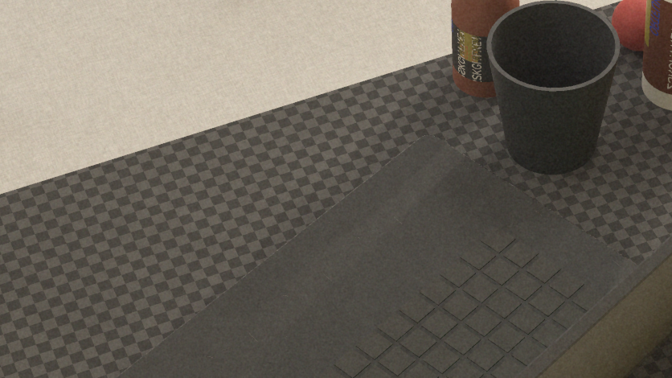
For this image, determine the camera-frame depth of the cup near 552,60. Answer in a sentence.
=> Relative to the camera, the cup near 552,60 sits at a depth of 1.46 m.
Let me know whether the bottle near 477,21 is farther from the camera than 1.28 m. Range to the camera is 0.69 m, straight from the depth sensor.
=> Nope
